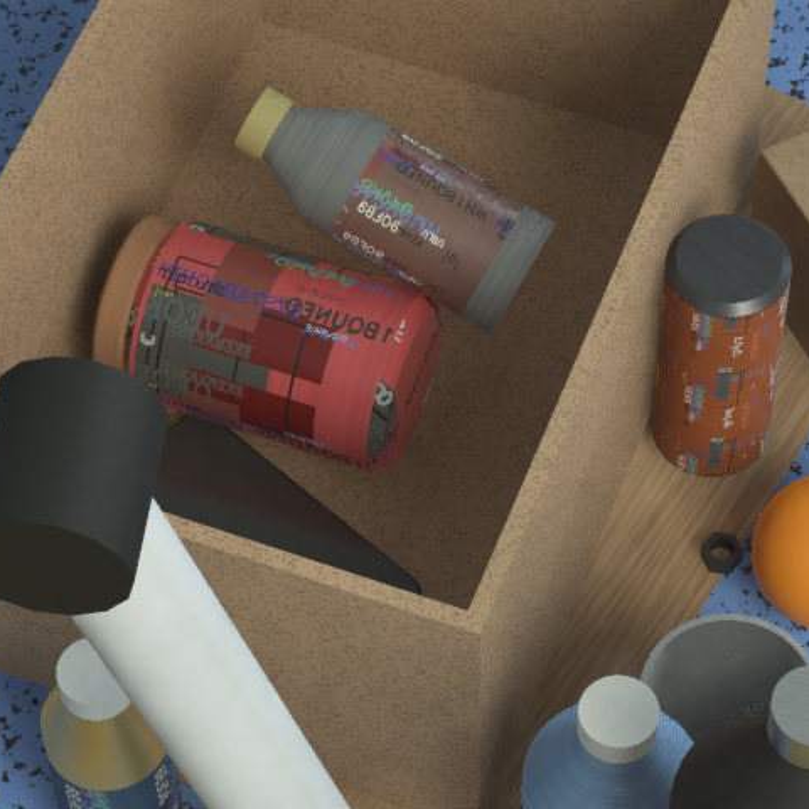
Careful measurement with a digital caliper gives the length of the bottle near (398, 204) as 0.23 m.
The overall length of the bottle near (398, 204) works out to 0.23 m.
